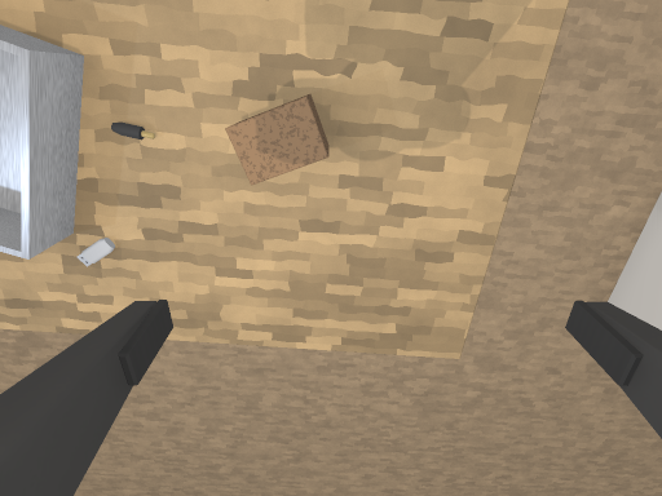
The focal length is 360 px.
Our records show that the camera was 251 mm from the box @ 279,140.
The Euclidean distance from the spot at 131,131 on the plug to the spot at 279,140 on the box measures 132 mm.
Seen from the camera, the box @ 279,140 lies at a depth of 251 mm.
